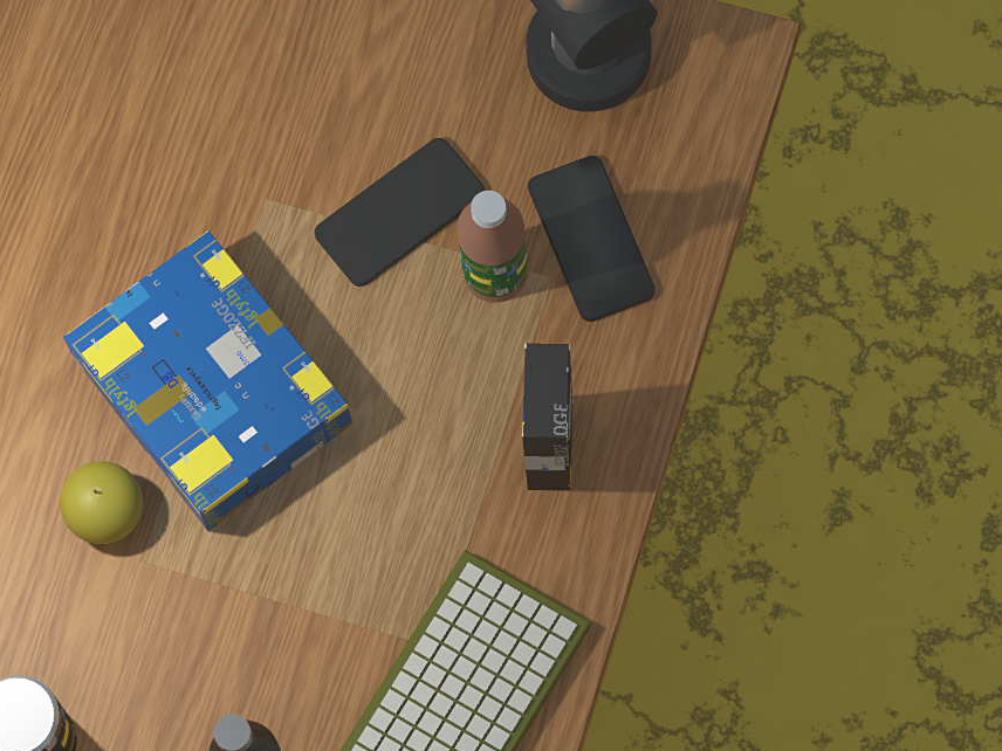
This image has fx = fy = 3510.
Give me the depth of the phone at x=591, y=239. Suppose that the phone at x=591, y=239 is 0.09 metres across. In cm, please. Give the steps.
Physical size ≈ 9.0 cm (as stated)
Edges: (555, 253), (627, 223)
Size in the image = √((627 - 555)² + (253 - 223)²) = 78 px
Depth = focal length × physical size / size in the image = 3510 × 9.0 / 78 = 405.0 cm
